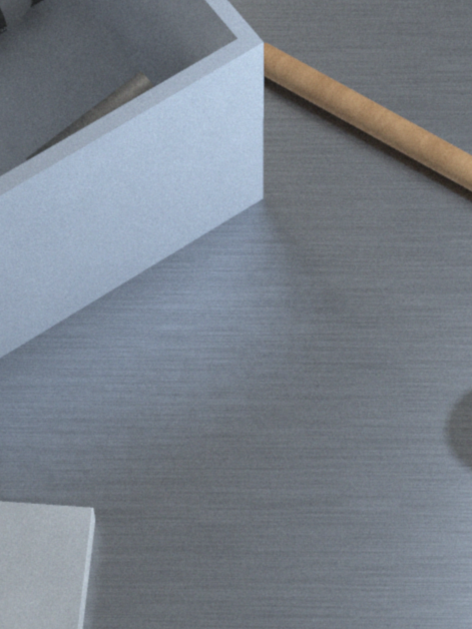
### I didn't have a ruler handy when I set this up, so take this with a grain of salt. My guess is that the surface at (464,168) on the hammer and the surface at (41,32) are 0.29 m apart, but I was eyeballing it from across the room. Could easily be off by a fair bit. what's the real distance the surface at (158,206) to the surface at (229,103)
0.11 m

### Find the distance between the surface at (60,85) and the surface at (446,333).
0.39 m

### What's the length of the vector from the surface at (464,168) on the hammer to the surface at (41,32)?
0.38 m

